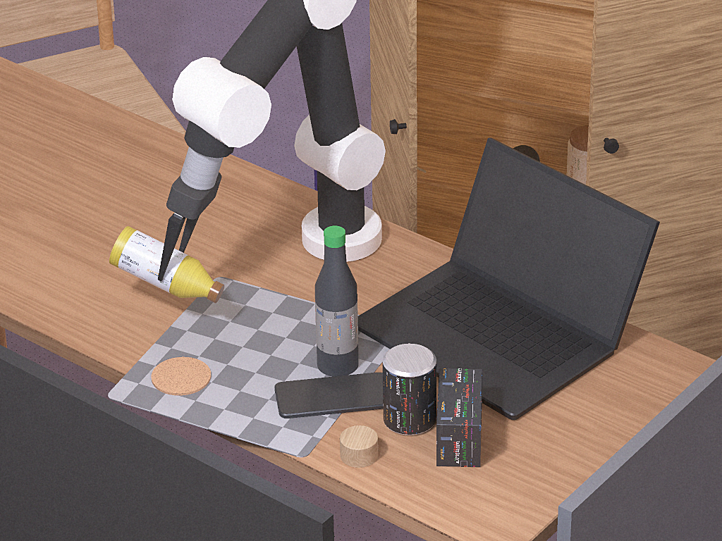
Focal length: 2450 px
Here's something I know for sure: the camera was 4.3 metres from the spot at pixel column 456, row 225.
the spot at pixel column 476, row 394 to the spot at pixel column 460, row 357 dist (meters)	0.15
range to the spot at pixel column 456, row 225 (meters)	4.3
